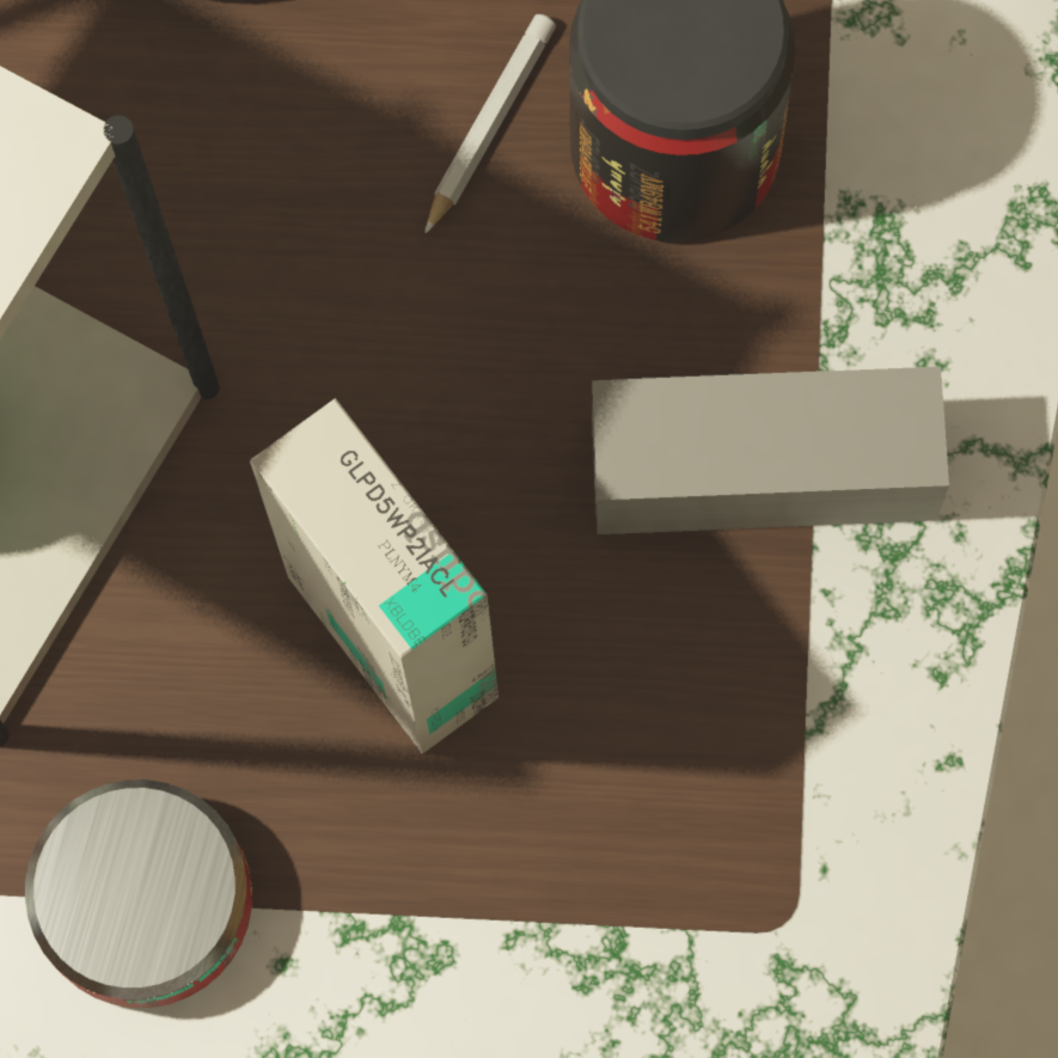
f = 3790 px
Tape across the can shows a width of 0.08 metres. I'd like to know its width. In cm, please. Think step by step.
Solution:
Actual size = 8.0 cm (your figure)
There's nothing to calculate: the width is 8.0 cm.
